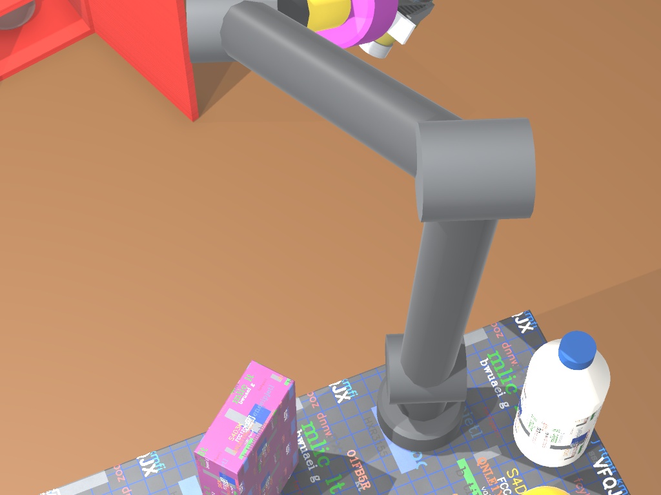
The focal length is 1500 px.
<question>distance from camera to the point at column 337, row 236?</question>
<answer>approx. 245.6 centimetres</answer>
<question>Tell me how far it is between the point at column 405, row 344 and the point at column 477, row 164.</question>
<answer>approx. 37.2 centimetres</answer>
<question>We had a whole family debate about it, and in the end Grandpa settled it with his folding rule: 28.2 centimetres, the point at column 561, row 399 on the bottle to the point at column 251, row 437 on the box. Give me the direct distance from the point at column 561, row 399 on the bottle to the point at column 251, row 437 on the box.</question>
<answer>28.2 centimetres</answer>
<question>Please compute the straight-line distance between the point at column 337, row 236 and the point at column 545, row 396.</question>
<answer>approx. 129.3 centimetres</answer>
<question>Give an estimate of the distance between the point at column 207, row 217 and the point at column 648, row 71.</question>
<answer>approx. 86.8 centimetres</answer>
